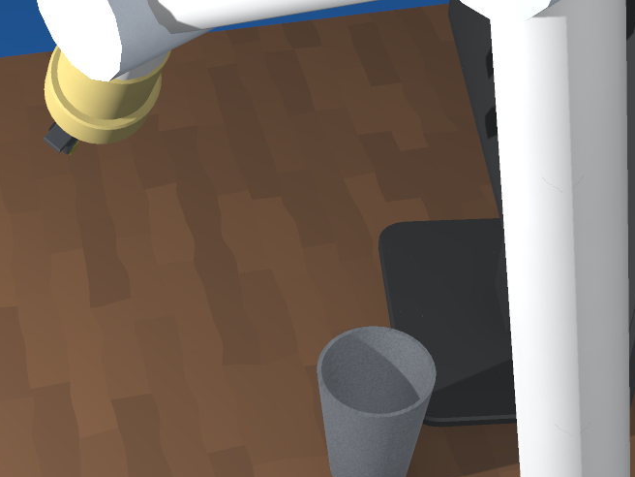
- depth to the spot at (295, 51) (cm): 141.5
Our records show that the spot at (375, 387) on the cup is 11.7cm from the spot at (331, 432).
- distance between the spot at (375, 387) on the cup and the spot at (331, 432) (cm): 11.7
